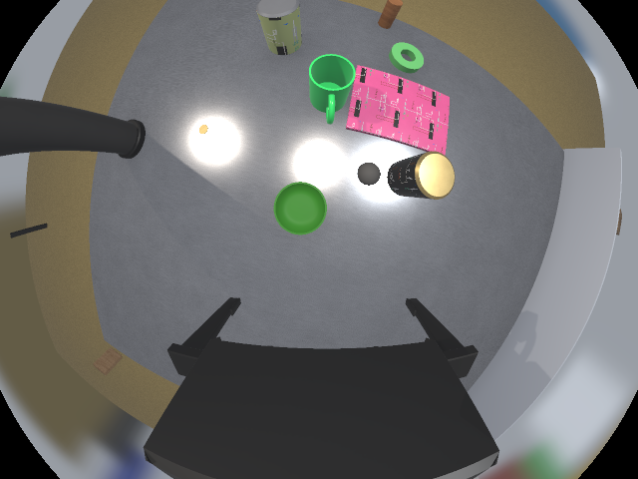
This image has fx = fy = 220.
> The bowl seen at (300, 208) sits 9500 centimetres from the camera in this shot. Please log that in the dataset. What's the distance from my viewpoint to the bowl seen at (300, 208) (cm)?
It looks closer to 37.5 centimetres, so I'd double-check that 9500 centimetres.
